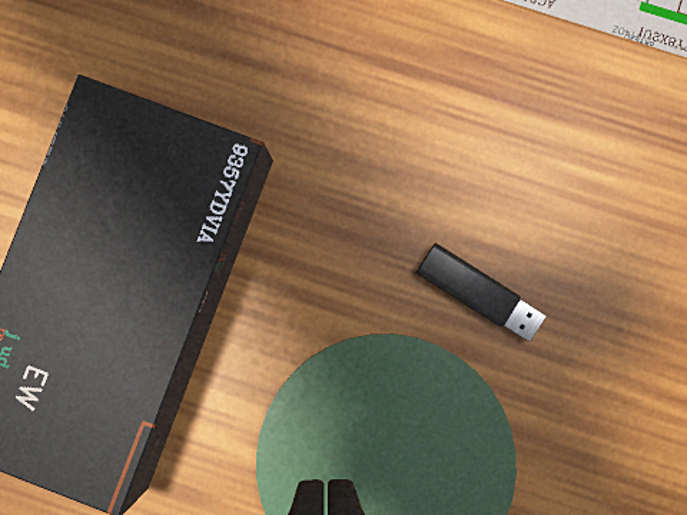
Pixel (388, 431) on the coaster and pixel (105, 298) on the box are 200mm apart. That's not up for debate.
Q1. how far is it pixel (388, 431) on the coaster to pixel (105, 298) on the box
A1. 200mm

